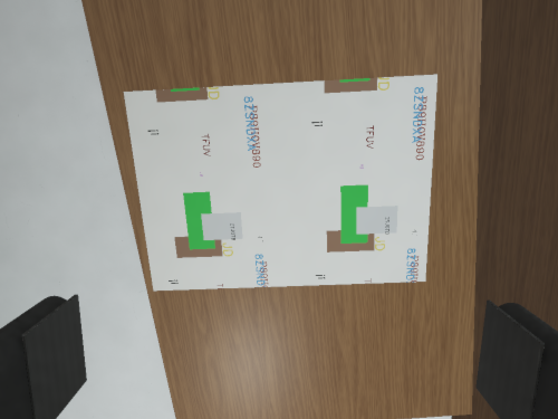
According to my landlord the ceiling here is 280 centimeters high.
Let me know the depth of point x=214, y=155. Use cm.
about 38.1 centimeters
